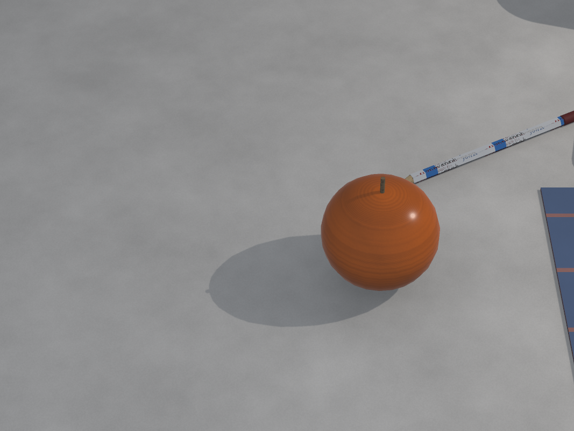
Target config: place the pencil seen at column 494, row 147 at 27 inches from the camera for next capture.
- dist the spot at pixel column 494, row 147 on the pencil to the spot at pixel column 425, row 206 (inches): 5
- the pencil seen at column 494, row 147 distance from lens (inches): 32
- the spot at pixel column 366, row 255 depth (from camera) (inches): 27
